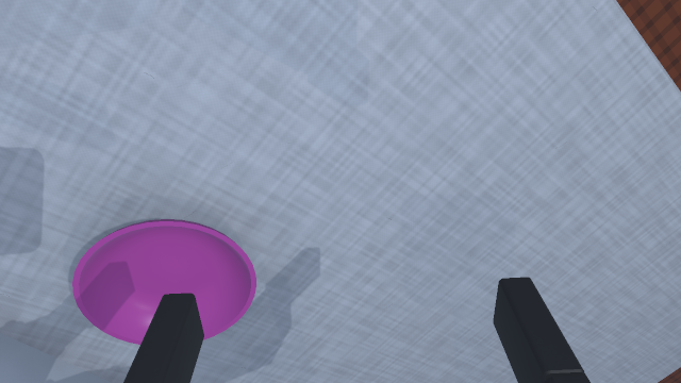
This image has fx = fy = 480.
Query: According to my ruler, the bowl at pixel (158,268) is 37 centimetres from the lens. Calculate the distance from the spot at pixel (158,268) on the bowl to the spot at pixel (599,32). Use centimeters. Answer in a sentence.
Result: It comes to 36.6 cm.
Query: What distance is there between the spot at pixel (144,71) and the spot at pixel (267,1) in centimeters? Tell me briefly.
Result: 8.5 cm
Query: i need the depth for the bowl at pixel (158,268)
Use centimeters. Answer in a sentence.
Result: It's 37 cm away.
